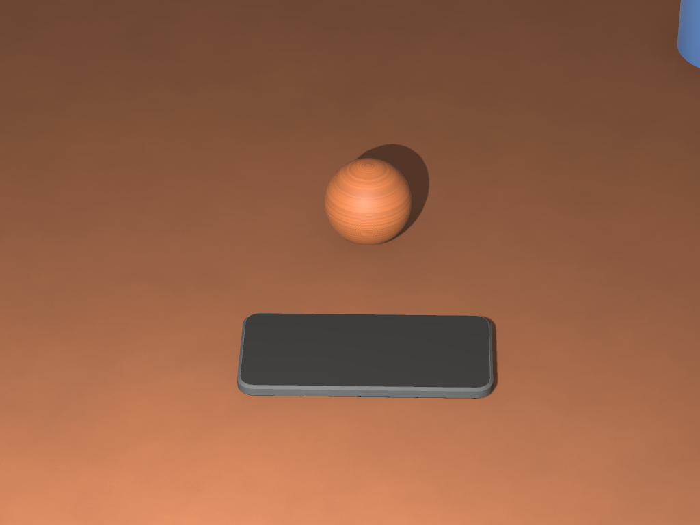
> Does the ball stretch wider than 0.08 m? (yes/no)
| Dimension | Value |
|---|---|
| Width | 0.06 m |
no
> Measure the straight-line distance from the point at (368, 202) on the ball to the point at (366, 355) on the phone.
0.13 m
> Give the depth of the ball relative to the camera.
1.71 m
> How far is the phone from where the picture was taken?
1.64 m
